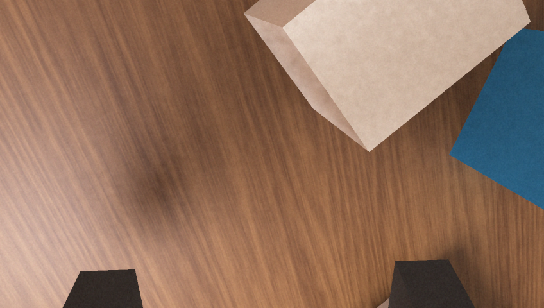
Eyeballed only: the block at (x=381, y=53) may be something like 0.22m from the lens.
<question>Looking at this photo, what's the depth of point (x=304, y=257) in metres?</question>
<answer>0.149m</answer>
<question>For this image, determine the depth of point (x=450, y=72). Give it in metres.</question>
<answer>0.096m</answer>
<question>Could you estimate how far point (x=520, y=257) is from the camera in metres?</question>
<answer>0.176m</answer>
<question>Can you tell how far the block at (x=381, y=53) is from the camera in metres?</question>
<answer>0.091m</answer>
